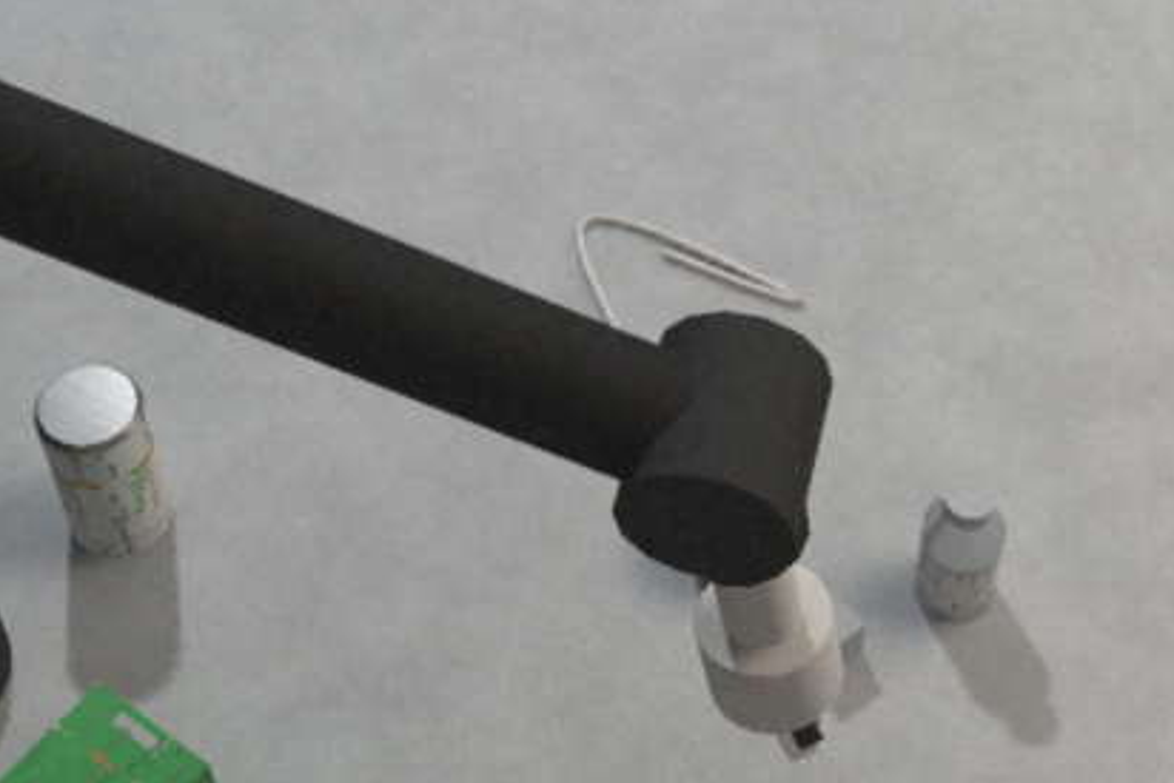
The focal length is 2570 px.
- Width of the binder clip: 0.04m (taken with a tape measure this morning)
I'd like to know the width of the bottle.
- About 0.05m
